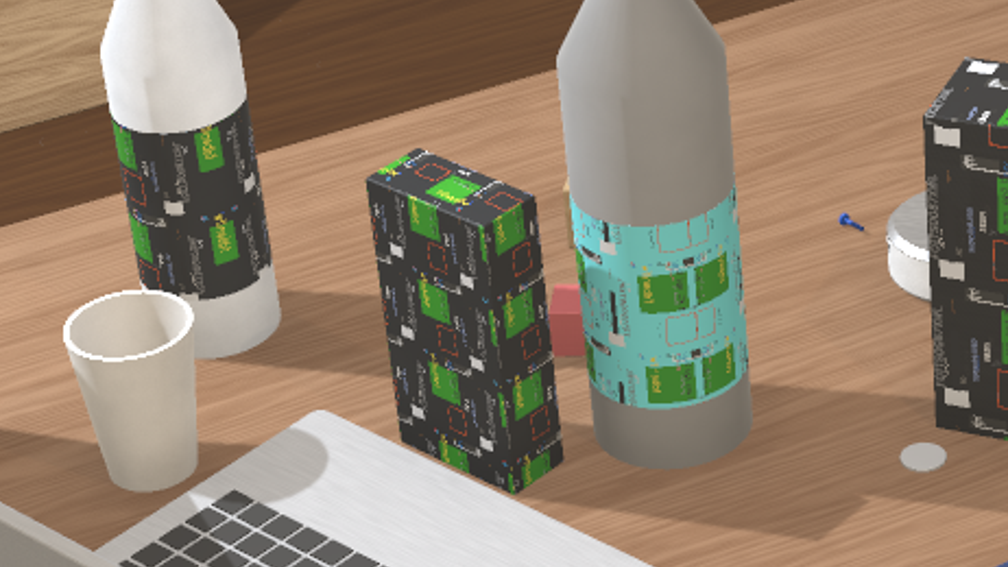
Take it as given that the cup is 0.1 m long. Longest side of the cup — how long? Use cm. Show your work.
Physical size: about 10.0 cm (your figure)
So the length is 10.0 cm.
